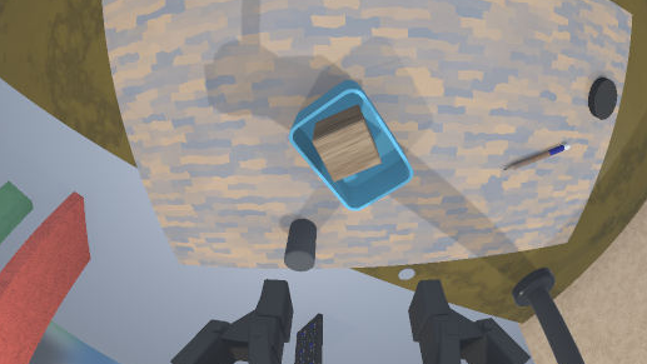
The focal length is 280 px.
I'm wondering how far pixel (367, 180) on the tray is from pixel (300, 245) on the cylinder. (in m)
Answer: 0.094 meters
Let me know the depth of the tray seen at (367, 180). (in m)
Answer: 0.282 meters
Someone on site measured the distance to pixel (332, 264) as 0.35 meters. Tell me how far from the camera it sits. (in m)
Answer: 0.35 meters
